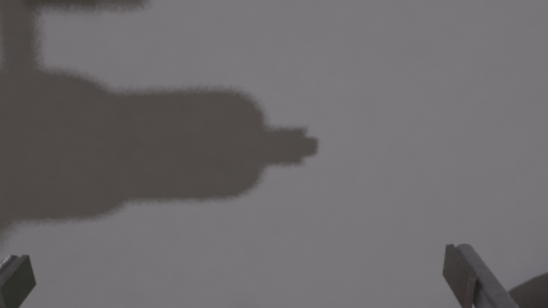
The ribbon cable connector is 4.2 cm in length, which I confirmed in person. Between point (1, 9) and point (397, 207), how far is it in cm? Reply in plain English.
Between point (397, 207) and point (1, 9), the distance is 18.5 cm.

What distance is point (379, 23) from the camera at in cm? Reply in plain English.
The z-distance from the camera to point (379, 23) is 17.5 cm.

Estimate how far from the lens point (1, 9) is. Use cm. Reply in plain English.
Along the camera's viewing axis, point (1, 9) is 17 cm out.

